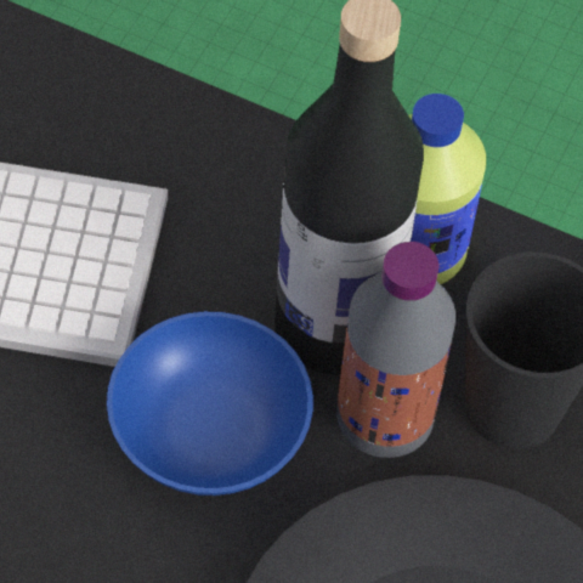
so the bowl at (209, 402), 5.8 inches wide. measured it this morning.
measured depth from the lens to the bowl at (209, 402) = 59.3 inches.
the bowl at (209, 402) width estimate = 5.8 inches.
